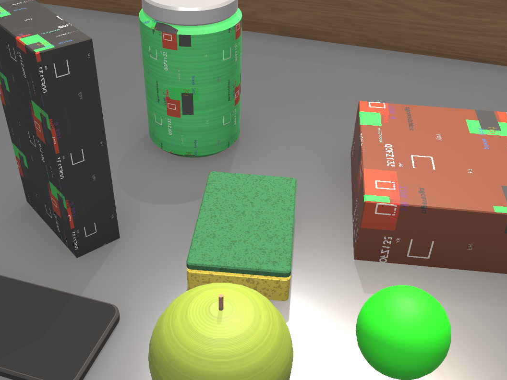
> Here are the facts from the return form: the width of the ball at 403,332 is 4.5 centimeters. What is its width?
4.5 centimeters
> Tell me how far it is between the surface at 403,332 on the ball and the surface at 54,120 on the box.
~20.4 centimeters
